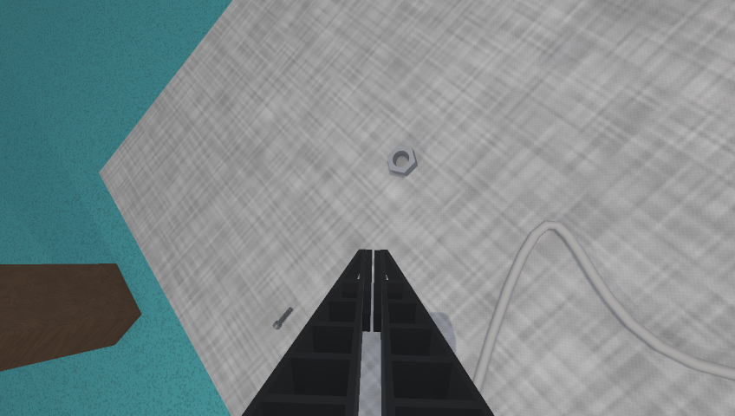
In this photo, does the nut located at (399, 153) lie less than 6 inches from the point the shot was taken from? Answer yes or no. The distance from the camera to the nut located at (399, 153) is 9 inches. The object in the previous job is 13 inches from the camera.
No
